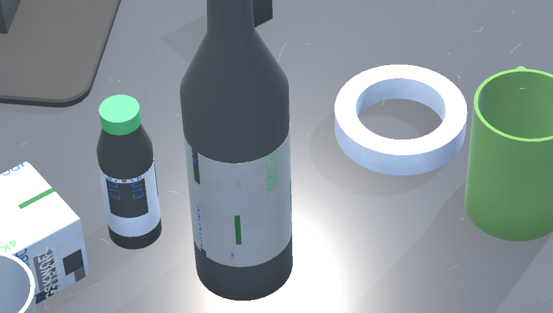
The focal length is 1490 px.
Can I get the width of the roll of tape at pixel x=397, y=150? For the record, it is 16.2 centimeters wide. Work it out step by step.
True span ≈ 16.2 cm (from the question)
Answer: 16.2 cm
